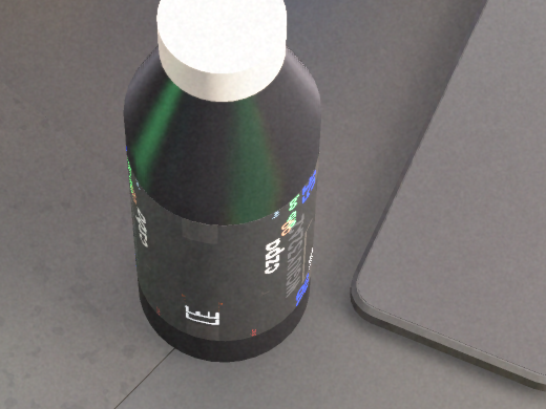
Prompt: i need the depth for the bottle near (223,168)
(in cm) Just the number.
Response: 55.7

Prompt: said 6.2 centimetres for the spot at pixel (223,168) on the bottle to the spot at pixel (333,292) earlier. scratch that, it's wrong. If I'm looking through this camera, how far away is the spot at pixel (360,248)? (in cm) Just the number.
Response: 67

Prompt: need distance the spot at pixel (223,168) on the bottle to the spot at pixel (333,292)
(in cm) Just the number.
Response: 11.6

